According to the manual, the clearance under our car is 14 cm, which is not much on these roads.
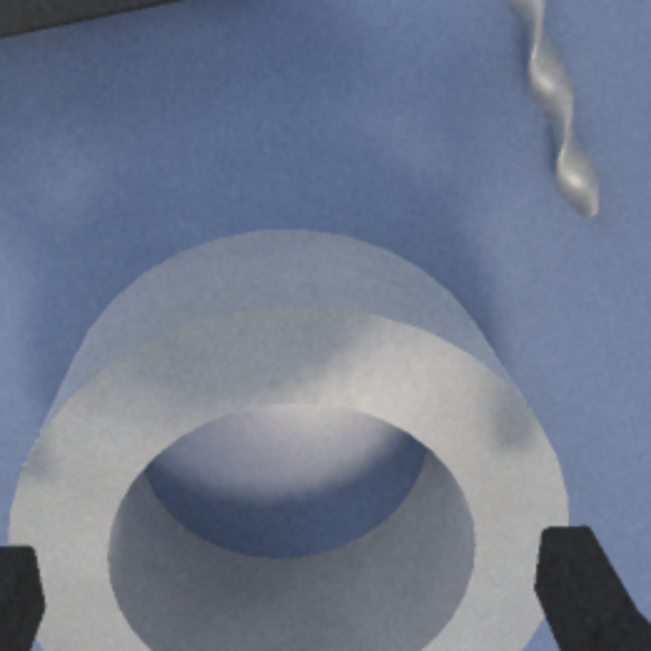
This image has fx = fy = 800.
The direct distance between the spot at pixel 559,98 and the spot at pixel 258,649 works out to 14.4 cm.
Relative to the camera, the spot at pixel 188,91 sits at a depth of 17.3 cm.
